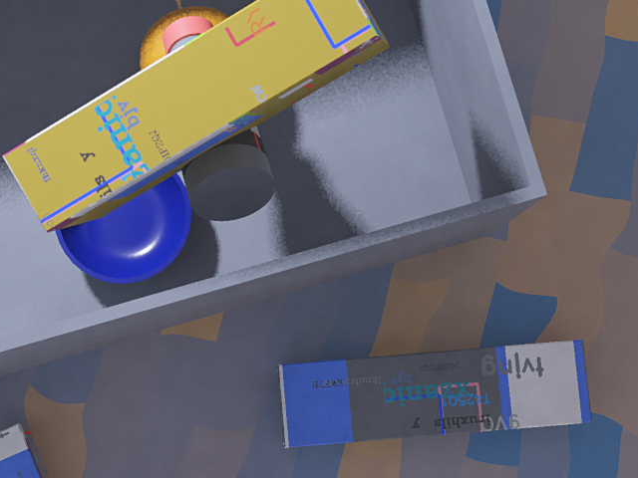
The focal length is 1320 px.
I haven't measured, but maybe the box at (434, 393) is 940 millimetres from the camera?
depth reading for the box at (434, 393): 762 millimetres
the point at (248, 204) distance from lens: 684 millimetres
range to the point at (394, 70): 818 millimetres
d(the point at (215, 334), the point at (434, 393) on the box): 138 millimetres
